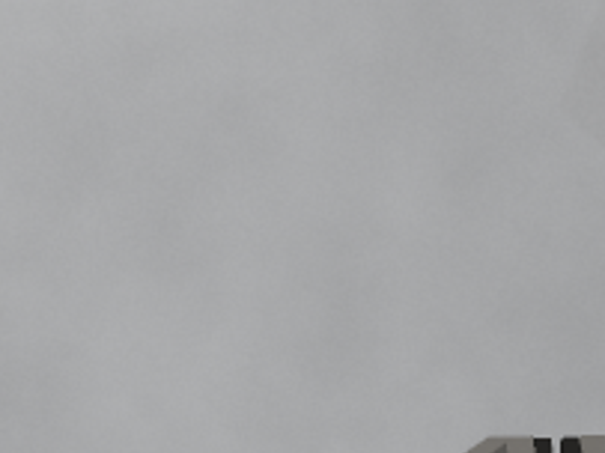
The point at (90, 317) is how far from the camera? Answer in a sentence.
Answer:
Measured from the camera, the point at (90, 317) is 36.5 cm away.
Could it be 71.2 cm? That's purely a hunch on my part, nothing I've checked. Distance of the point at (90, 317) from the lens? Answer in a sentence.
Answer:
The z-distance from the camera to the point at (90, 317) is 36.5 cm.
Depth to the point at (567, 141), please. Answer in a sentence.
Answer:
The camera sees the point at (567, 141) at a depth of 35.1 cm.
